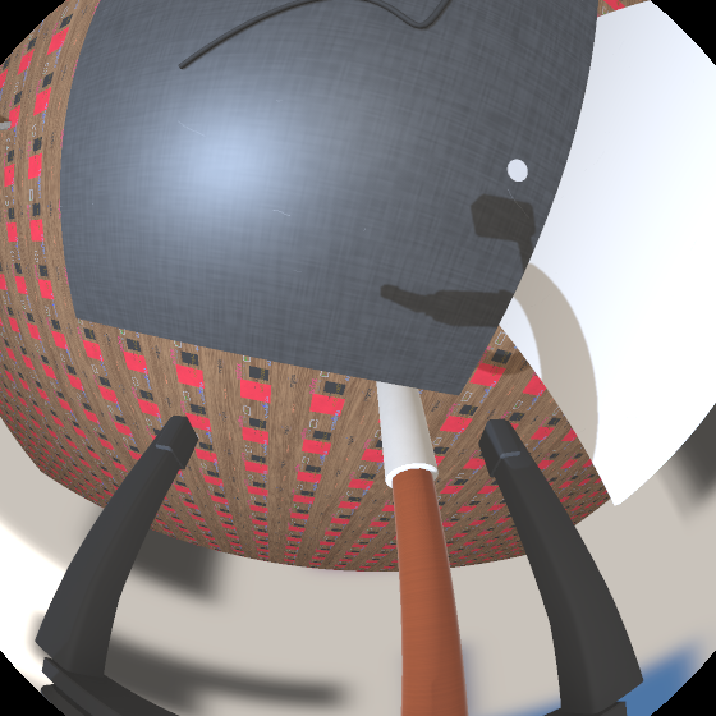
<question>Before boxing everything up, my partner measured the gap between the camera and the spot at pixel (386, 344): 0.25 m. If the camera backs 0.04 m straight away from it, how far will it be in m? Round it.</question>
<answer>It works out to 0.29 m.</answer>
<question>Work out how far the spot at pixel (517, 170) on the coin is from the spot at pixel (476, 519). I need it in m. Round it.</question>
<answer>I get 2.28 m.</answer>
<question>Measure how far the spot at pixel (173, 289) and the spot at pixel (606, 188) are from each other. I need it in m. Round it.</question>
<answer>I get 0.57 m.</answer>
